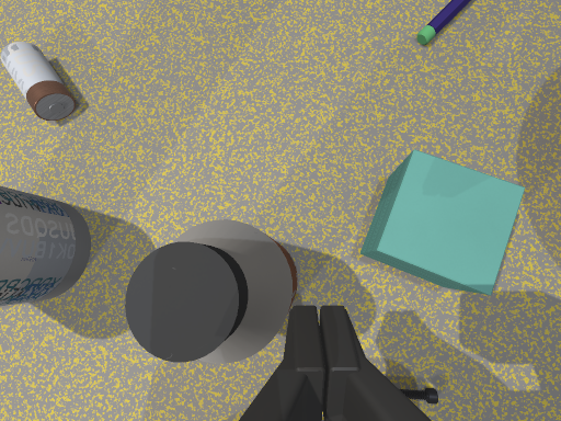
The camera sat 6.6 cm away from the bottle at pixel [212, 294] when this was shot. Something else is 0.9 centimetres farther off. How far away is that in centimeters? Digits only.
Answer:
7.5
